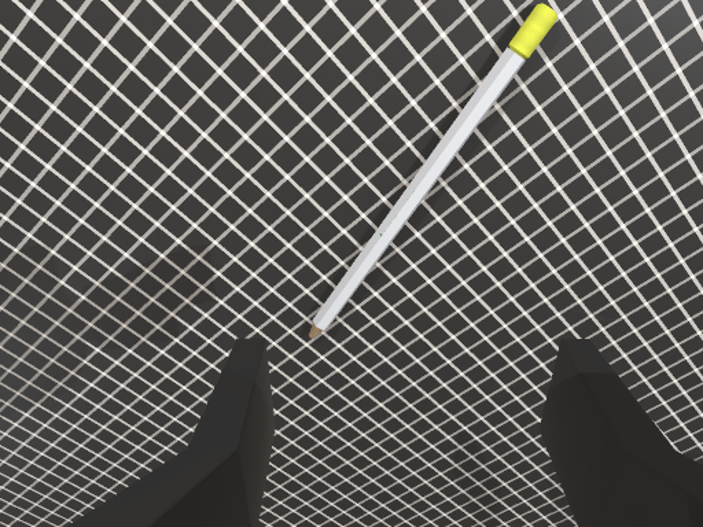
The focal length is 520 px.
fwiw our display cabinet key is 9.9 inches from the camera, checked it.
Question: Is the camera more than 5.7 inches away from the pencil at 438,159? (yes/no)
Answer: Yes

